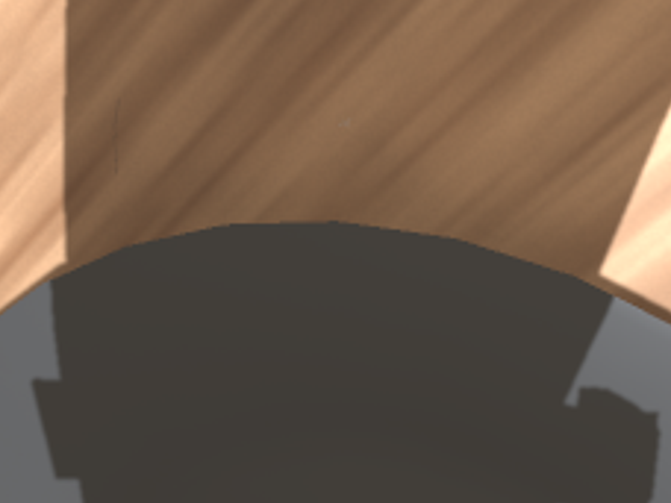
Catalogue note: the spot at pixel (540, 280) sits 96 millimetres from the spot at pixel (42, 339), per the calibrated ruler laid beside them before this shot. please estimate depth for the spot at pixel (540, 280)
around 168 millimetres
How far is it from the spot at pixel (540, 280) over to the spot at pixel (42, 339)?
96 millimetres
